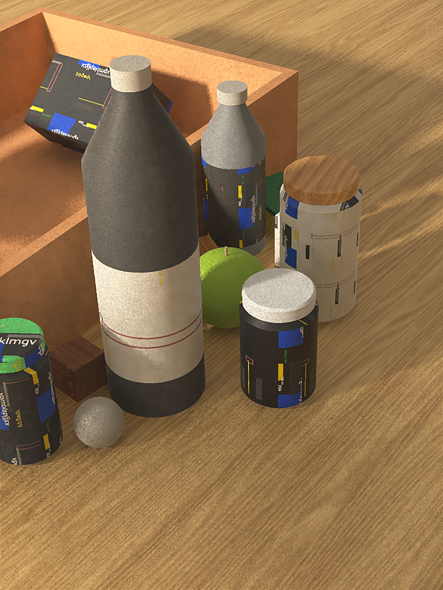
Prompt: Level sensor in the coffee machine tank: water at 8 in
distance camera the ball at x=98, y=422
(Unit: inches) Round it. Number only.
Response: 33

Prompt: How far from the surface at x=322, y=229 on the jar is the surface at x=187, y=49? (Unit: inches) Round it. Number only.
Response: 17

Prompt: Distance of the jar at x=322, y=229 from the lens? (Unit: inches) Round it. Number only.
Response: 37

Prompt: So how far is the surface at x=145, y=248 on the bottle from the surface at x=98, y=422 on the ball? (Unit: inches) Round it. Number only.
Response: 6

